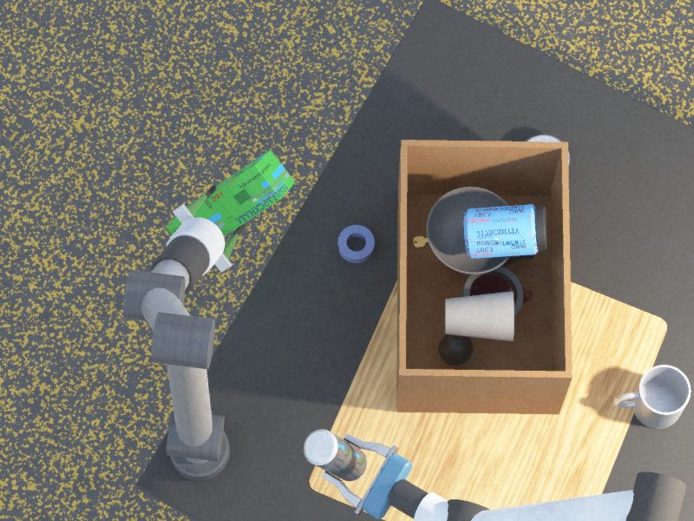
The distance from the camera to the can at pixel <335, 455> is 3.12 m.
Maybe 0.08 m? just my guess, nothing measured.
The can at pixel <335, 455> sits 3.12 m from the camera.
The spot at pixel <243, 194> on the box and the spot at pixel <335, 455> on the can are 0.47 m apart.
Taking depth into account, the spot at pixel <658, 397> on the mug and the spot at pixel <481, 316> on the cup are 0.36 m apart.
